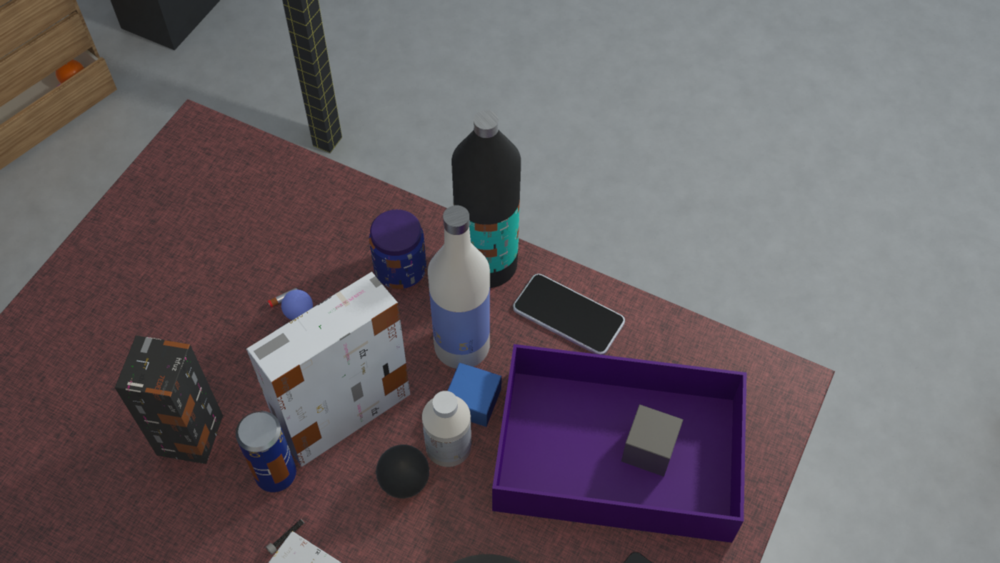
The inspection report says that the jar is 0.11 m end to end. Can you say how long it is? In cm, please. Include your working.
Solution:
True size = 11.0 cm (from the question)
No estimate is needed, so the answer is 11.0 cm.
